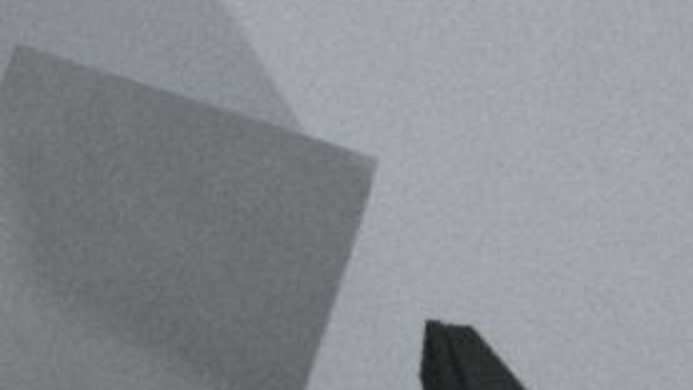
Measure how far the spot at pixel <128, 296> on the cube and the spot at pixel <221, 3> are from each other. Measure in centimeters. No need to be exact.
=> Approx. 8 centimeters
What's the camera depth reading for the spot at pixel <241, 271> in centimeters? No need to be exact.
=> Approx. 12 centimeters
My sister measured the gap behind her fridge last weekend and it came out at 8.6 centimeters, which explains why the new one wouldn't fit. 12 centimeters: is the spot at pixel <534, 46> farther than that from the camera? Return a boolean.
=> True
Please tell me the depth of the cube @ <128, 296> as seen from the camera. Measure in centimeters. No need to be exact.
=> Approx. 12 centimeters
